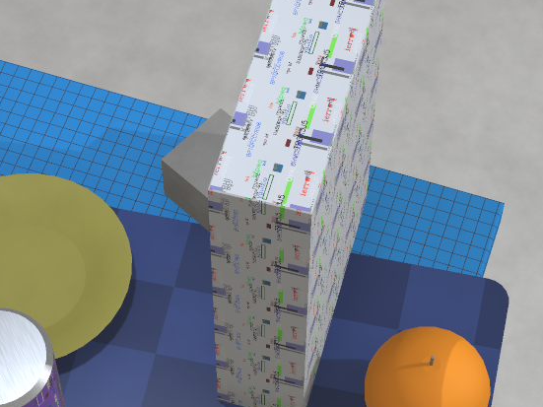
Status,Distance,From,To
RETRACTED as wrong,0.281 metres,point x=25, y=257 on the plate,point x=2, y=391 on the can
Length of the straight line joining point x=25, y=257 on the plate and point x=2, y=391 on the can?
That's roughly 0.186 metres.
